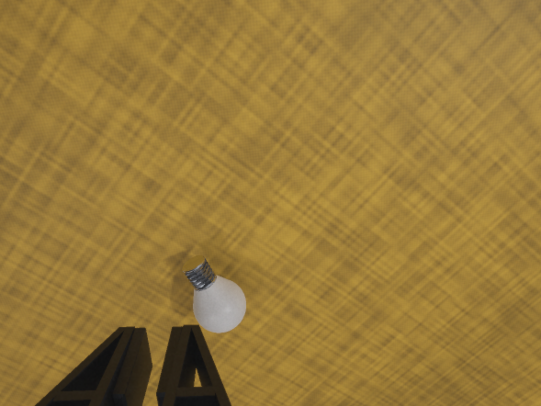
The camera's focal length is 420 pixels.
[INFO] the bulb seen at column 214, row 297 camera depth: 19 centimetres.
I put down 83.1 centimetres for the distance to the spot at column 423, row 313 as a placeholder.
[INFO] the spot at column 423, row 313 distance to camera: 23.2 centimetres.
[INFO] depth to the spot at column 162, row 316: 21.9 centimetres.
